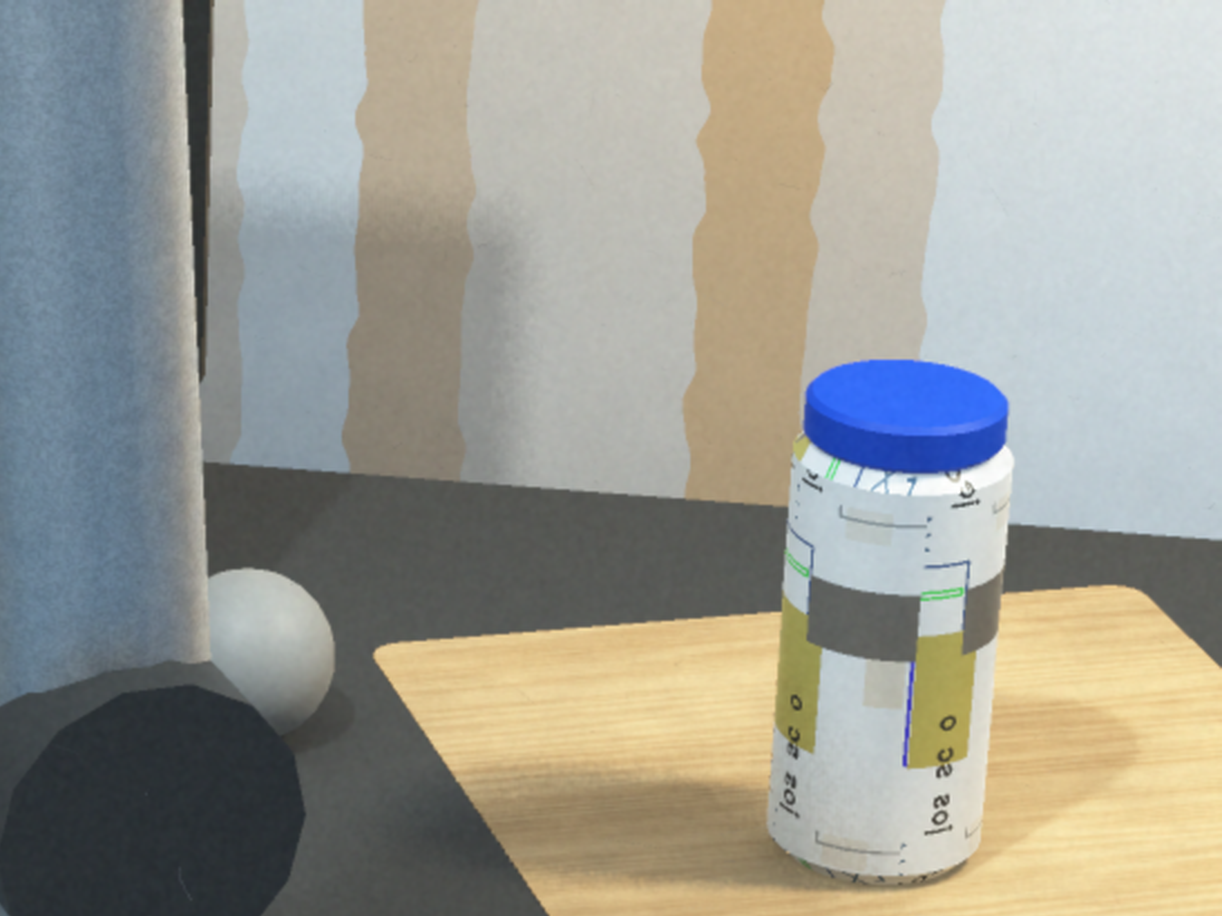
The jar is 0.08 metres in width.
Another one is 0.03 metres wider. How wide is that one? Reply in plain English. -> That comes to 0.11 metres.
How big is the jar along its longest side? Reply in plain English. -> Along its longest axis, the jar measures 0.2 metres.
